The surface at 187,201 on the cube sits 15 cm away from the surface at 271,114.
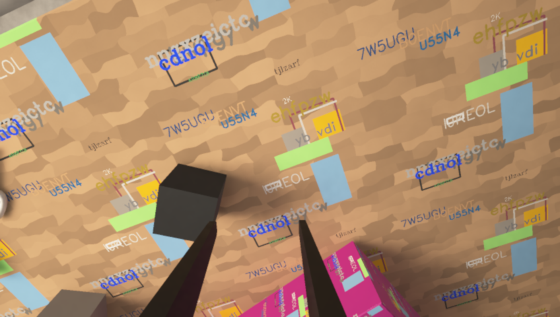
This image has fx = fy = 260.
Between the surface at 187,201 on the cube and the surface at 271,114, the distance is 15 cm.
